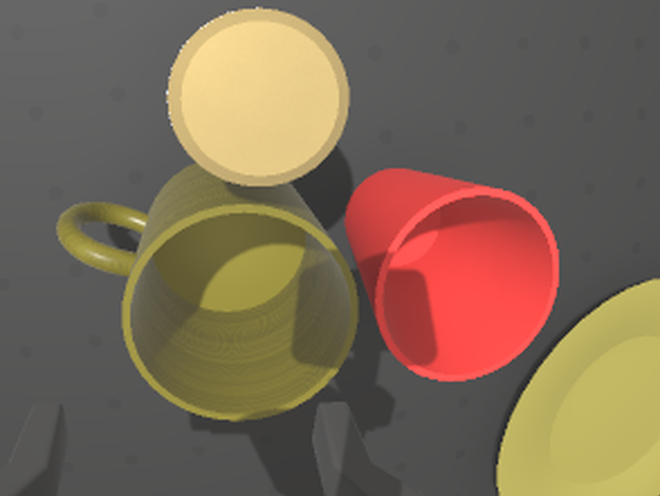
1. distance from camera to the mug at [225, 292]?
31.7 centimeters
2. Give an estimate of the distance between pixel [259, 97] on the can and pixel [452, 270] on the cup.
17.6 centimeters
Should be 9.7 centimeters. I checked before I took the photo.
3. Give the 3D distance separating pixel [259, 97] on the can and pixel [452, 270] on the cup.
9.7 centimeters
